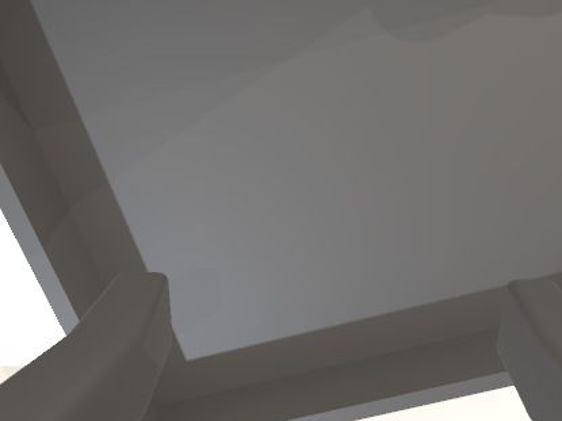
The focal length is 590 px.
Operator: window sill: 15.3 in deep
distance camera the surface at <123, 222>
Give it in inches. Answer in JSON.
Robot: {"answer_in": 8.1}
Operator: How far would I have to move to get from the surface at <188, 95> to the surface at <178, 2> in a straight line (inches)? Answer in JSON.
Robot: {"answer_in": 1.1}
